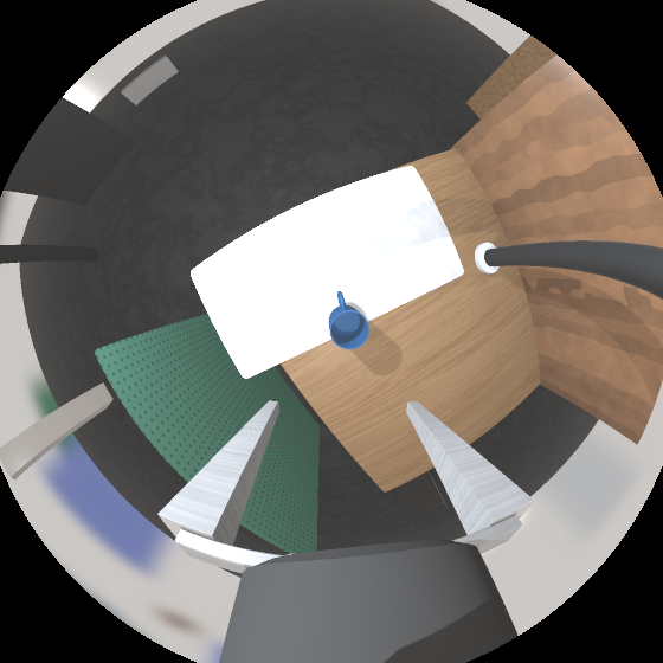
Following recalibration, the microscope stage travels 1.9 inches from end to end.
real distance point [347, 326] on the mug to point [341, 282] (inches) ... 4.1
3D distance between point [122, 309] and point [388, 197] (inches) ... 75.3
